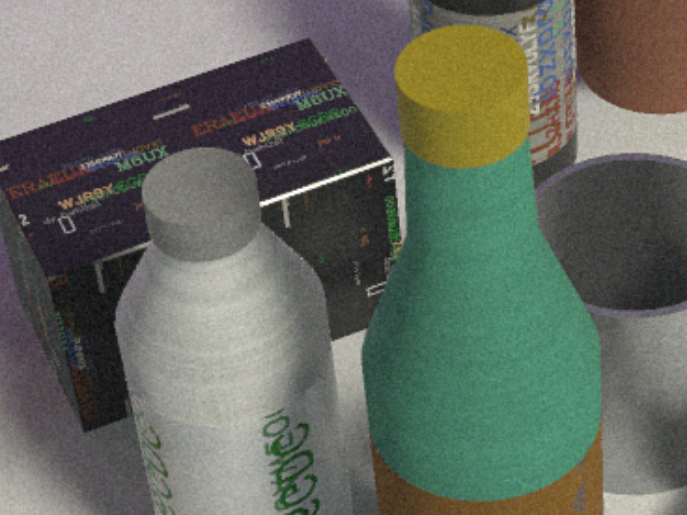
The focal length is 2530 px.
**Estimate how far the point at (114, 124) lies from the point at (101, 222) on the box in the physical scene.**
4.5 cm.

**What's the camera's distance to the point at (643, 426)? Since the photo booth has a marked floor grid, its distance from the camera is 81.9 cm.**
81.9 cm.

